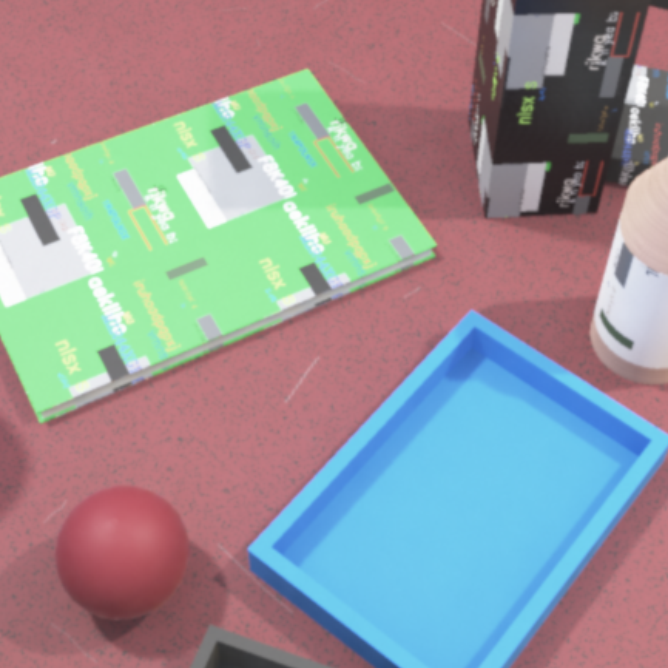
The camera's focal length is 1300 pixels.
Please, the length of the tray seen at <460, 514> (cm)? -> approximately 16.9 cm
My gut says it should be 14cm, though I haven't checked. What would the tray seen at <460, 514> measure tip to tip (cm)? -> approximately 16.9 cm
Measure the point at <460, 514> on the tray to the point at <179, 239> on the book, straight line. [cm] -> approximately 21.2 cm
